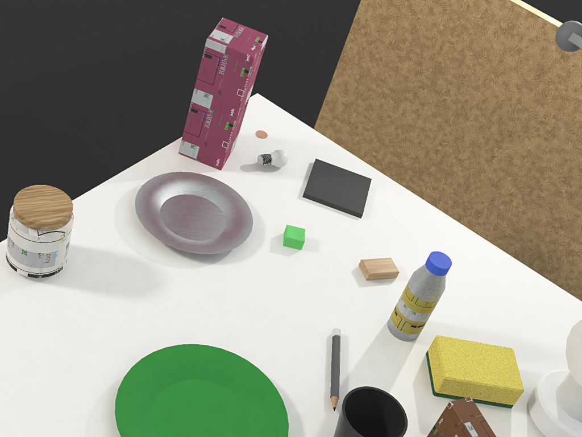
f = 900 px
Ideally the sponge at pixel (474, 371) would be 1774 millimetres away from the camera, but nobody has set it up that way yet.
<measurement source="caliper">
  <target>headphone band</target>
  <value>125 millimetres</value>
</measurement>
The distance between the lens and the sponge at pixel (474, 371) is 1111 millimetres.
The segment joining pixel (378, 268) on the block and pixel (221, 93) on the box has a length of 324 millimetres.
